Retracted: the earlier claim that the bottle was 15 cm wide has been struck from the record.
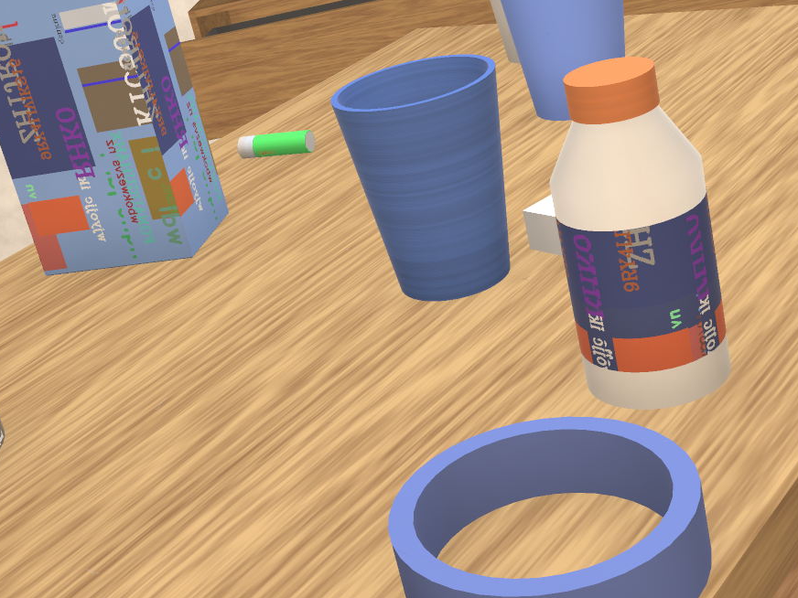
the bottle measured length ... 12 cm
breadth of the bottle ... 5 cm
